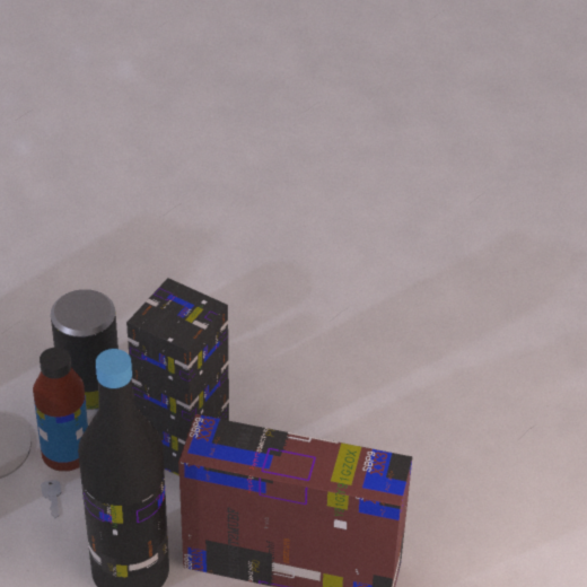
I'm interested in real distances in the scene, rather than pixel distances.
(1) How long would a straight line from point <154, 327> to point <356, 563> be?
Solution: About 1 foot.
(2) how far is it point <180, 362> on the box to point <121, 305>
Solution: About 1 foot.
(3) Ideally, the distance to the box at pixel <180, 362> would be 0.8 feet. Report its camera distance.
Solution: About 5.4 feet.
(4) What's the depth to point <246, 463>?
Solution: About 5.2 feet.
